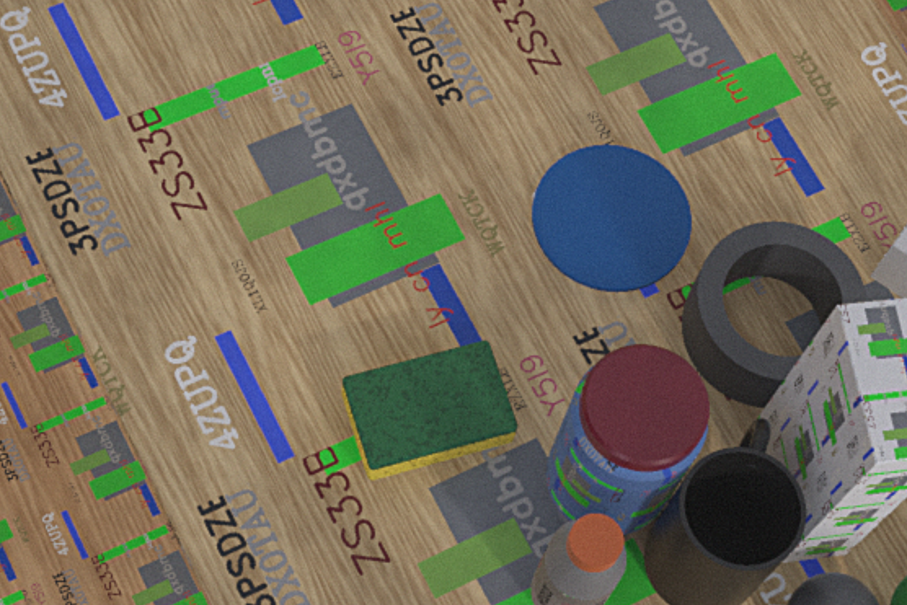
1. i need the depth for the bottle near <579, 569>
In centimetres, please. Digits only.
97.5
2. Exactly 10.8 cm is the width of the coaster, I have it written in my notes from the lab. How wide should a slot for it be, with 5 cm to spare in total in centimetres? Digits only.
15.8
